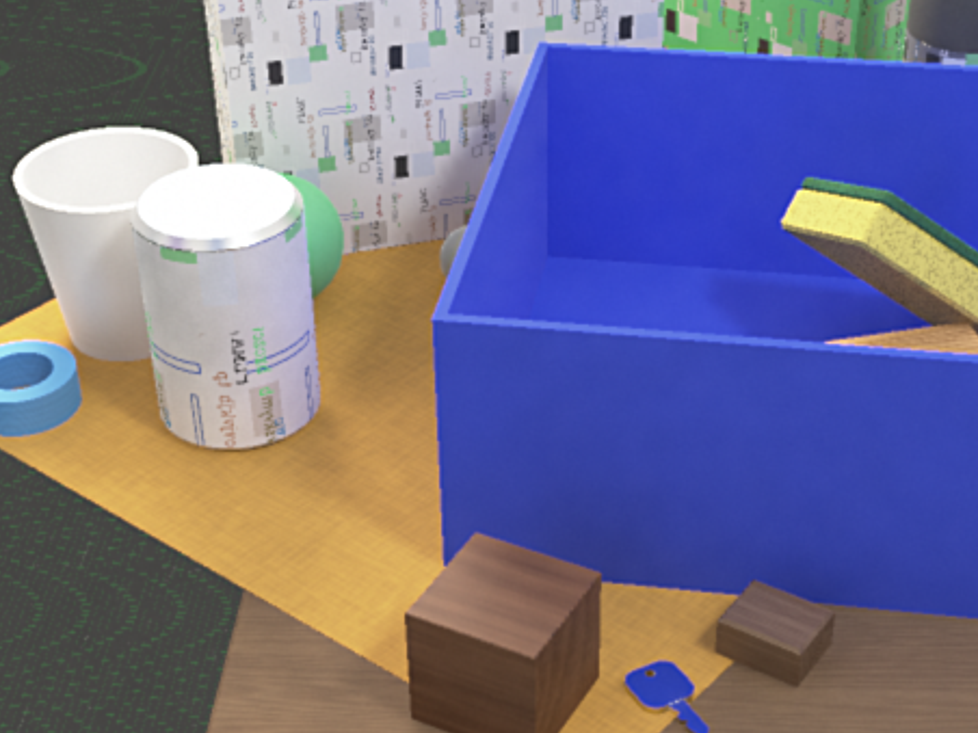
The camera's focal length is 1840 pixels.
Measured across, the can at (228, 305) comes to 72 millimetres.
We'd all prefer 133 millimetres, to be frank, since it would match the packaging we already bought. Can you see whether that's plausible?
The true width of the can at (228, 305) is 72 millimetres.
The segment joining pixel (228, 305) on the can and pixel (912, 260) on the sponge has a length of 297 millimetres.
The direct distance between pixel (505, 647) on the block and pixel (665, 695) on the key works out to 82 millimetres.
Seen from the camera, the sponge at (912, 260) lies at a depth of 802 millimetres.
